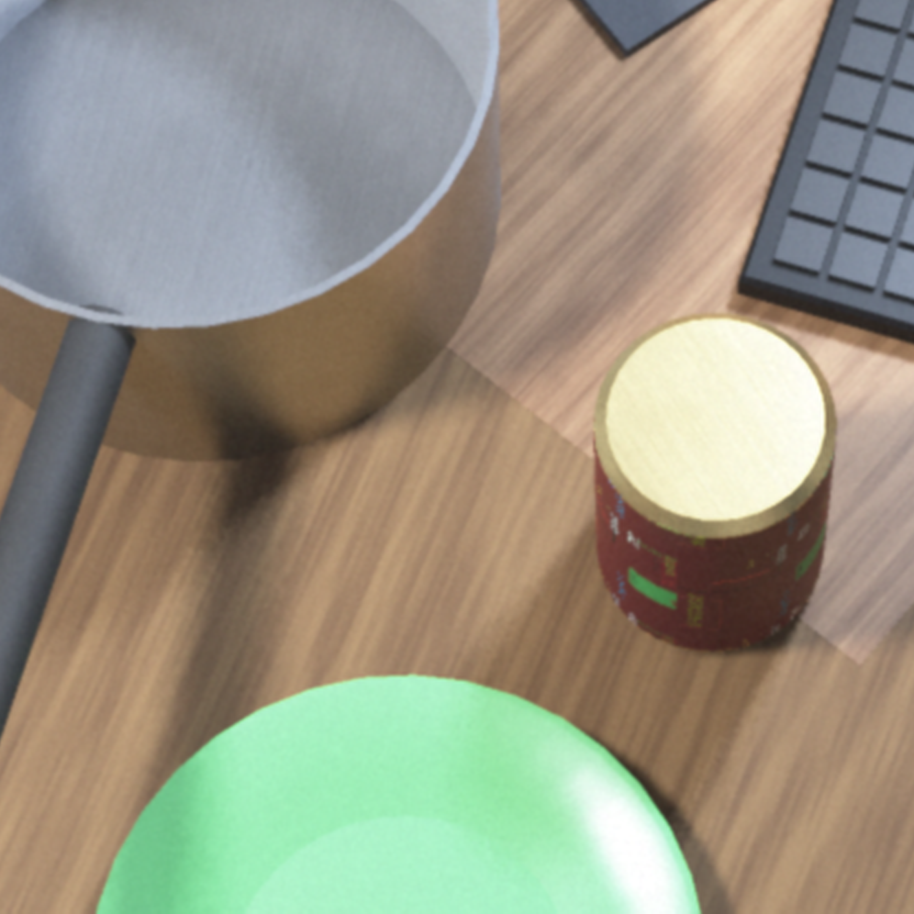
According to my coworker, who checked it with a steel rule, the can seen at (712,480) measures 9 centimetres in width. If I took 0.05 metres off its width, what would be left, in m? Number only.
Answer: 0.04
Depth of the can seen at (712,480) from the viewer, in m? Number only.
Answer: 1.64
